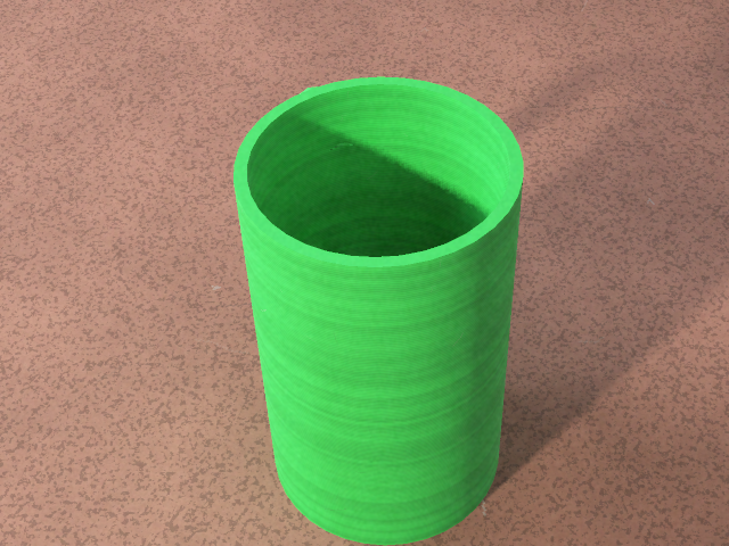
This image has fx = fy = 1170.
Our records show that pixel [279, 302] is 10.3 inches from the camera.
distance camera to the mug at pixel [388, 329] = 10 inches.
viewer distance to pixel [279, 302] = 10.3 inches.
